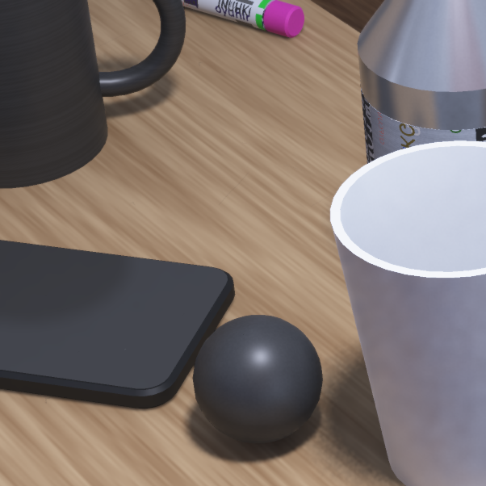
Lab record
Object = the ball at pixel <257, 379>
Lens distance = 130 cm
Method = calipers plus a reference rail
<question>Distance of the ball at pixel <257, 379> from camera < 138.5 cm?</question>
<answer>Yes.</answer>
